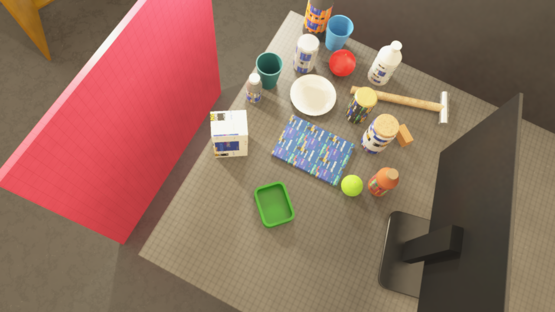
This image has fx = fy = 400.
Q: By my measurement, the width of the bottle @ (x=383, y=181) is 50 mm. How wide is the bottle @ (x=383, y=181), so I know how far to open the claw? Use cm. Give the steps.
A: True span ≈ 5.0 cm (from the question)
So the width is 5.0 cm.
